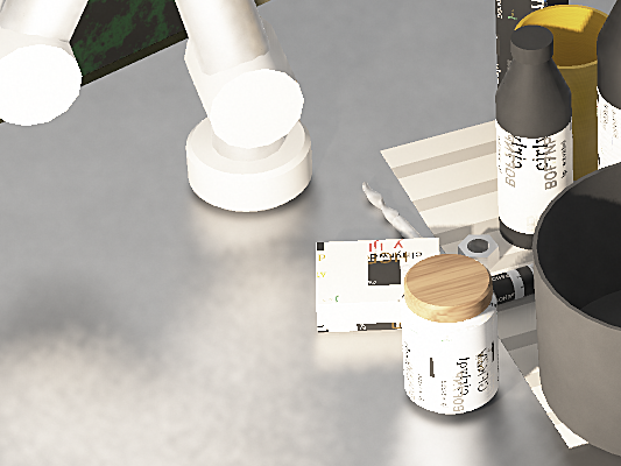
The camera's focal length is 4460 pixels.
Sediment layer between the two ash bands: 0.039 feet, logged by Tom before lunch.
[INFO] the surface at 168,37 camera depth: 16.5 feet.
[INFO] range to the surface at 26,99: 10.4 feet.
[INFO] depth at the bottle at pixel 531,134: 10.4 feet.
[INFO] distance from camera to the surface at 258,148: 10.7 feet.
